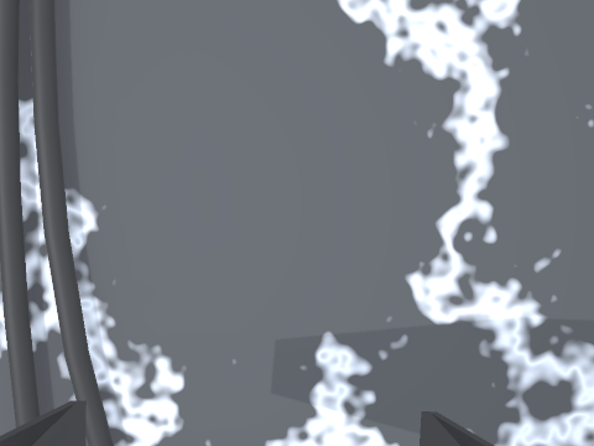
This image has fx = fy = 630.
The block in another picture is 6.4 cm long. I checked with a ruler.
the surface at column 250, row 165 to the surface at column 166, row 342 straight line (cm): 6
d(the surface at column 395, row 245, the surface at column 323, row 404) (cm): 5
